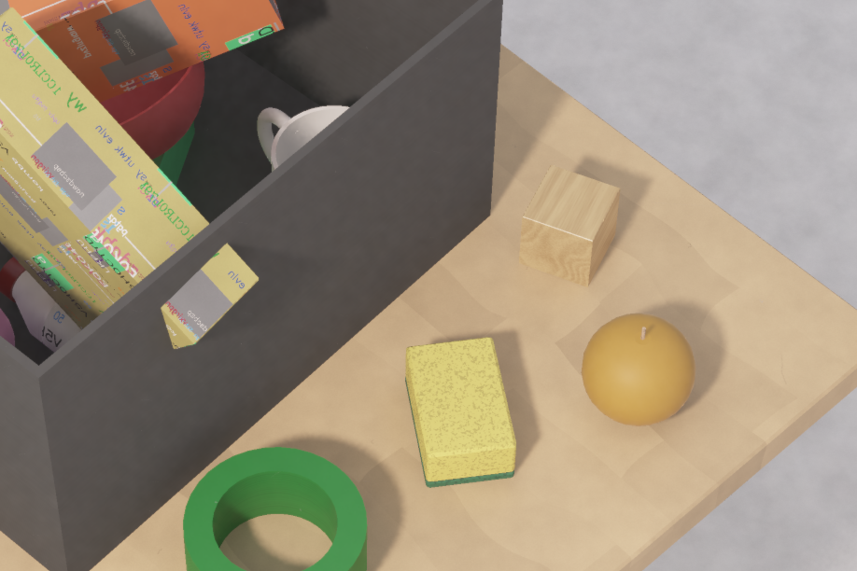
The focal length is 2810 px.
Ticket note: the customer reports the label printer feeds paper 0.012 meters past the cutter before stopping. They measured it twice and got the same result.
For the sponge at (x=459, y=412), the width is 0.06 meters.
